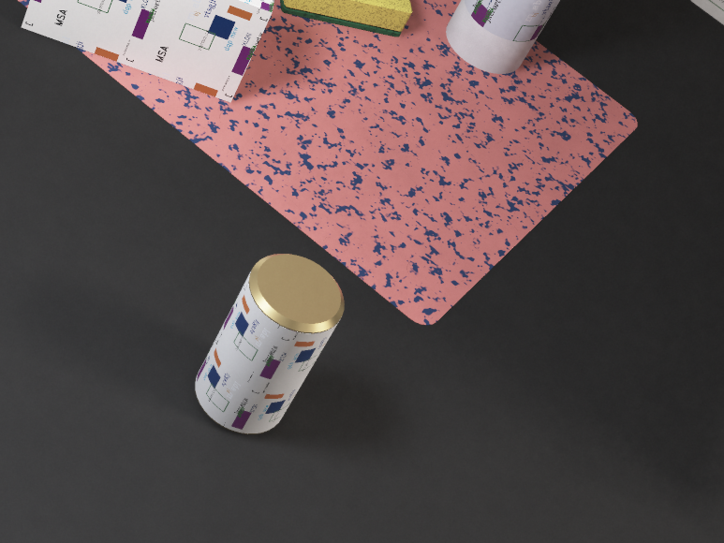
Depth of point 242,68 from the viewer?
About 1397 millimeters.
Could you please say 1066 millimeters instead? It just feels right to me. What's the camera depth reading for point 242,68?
About 1397 millimeters.
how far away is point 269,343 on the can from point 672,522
About 363 millimeters.
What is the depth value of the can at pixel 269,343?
About 1133 millimeters.
